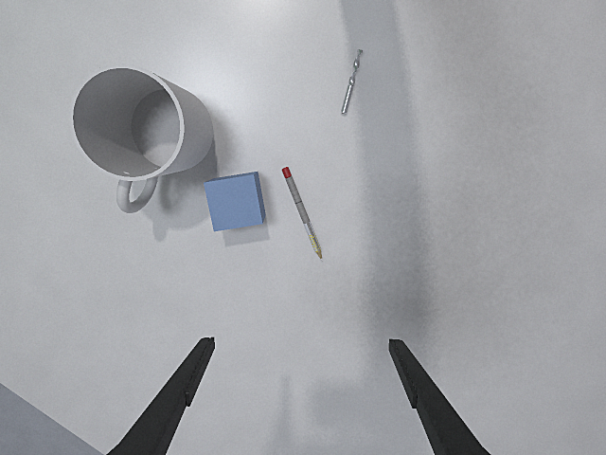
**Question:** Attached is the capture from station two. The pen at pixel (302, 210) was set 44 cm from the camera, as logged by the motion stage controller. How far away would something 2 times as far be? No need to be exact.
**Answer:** 88 cm

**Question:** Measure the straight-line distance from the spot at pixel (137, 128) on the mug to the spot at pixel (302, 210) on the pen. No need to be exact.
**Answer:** 20 cm

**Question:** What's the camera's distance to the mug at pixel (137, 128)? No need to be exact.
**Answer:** 42 cm

